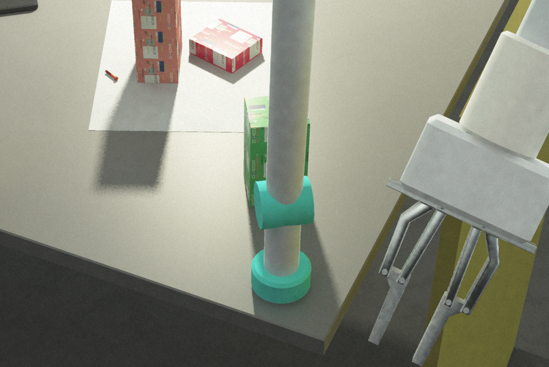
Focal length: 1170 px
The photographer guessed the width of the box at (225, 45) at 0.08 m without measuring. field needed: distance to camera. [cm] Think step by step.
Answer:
Real size ≈ 9.4 cm
Edge pixels: (199, 32), (252, 58)
Size in the image = sqrt((252 - 199)^2 + (58 - 32)^2) = 59 px
Distance = focal length * real size / size in the image = 1170 * 9.4 / 59 = 186.4 cm
